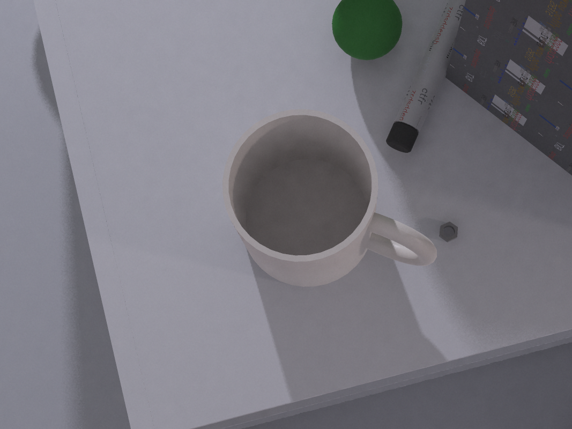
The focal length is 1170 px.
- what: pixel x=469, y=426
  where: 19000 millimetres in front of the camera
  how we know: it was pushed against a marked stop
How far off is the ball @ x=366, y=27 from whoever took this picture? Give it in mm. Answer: 645 millimetres
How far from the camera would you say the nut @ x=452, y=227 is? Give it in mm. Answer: 656 millimetres
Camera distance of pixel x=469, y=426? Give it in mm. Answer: 19000 millimetres can't be right. It looks like about 920 millimetres.
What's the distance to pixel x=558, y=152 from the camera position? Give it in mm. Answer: 643 millimetres
